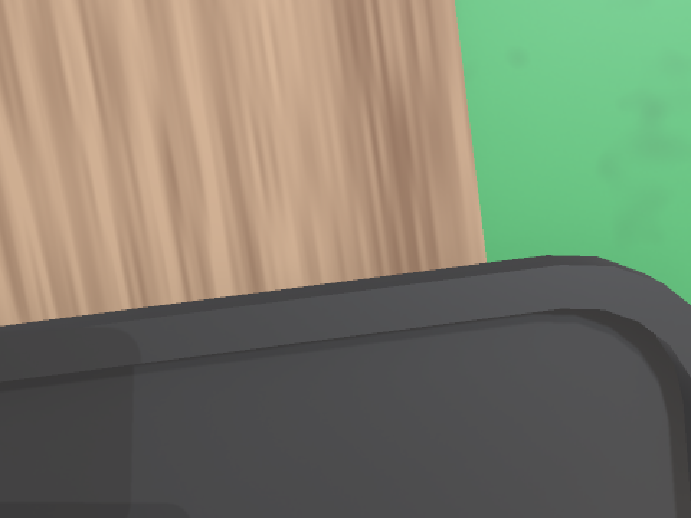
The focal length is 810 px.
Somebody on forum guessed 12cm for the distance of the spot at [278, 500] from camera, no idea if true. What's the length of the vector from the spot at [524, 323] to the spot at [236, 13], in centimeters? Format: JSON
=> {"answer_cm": 7.7}
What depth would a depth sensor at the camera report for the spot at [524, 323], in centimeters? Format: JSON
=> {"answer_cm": 15}
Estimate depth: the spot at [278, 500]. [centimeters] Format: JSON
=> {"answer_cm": 15.7}
